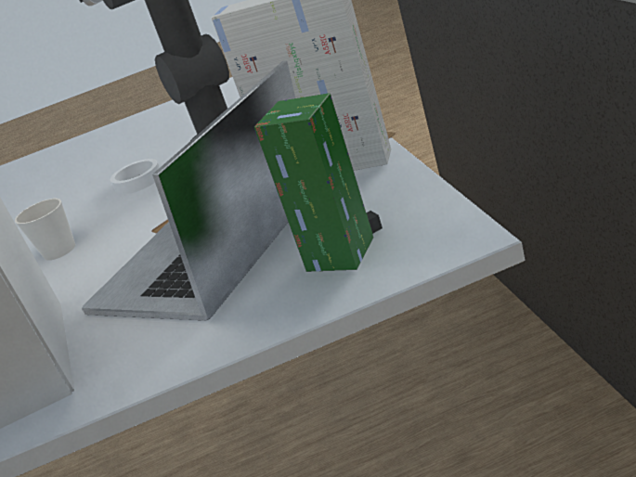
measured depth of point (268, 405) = 1.848 m
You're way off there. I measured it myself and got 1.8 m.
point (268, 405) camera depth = 1.8 m
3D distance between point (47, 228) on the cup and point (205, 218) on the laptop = 0.405 m
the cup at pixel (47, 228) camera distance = 1.163 m
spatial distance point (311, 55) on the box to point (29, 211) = 0.528 m
